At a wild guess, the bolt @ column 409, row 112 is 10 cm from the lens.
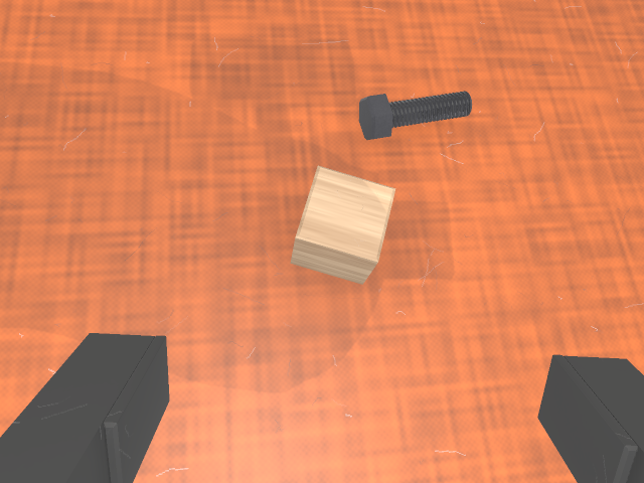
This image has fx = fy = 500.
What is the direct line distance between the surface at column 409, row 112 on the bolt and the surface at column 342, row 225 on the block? 7.5 cm
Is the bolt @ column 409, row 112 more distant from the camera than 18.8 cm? yes
